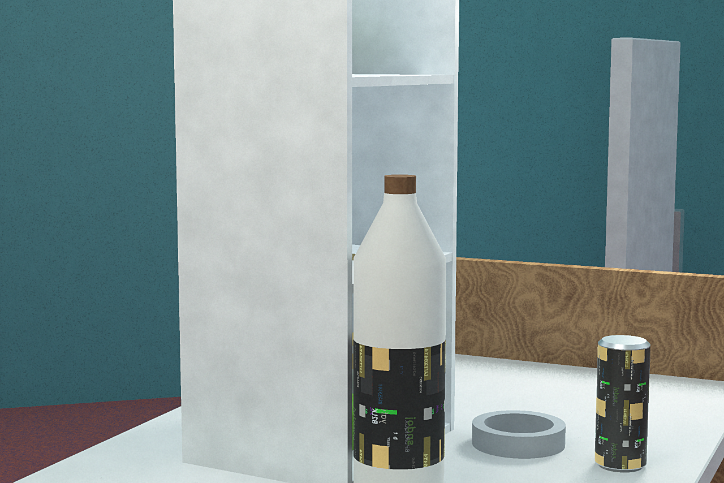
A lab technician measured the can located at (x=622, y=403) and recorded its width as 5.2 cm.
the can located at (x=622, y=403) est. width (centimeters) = 5.2
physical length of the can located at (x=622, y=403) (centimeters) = 13.9
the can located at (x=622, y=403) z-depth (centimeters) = 126.9
